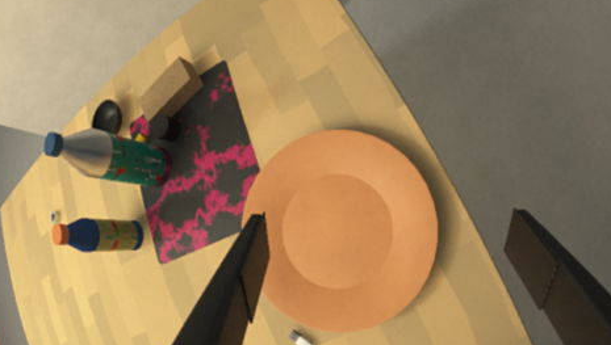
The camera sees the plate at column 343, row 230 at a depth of 427 mm.
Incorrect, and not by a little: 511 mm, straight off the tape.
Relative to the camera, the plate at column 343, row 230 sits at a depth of 511 mm.
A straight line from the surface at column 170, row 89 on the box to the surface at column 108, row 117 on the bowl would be 232 mm long.
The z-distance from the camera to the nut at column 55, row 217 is 775 mm.
